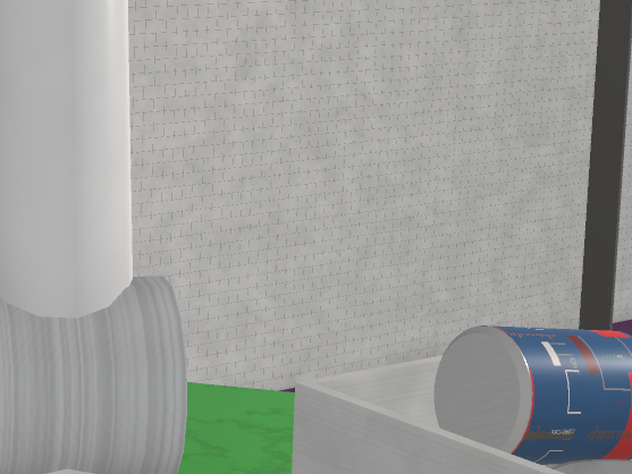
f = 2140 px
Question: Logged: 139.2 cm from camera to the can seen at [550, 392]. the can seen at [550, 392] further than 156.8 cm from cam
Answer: No

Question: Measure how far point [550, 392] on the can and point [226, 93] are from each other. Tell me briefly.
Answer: It comes to 440.8 cm.

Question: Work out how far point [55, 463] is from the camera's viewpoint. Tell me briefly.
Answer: 131.4 cm from the camera.

